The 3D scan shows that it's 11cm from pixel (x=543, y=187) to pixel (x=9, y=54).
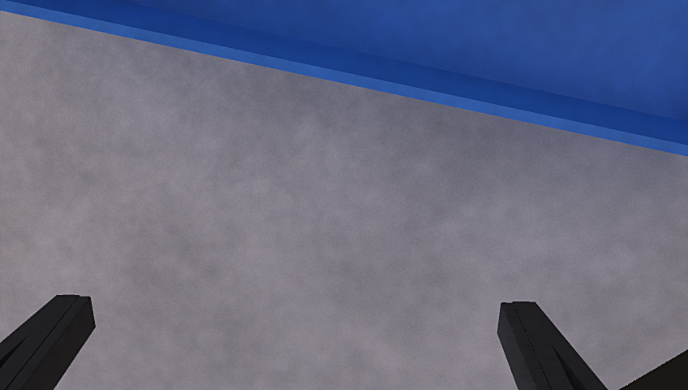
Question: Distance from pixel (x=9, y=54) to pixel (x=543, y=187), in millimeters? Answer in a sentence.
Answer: As the crow flies, pixel (x=543, y=187) to pixel (x=9, y=54) is 110 mm.

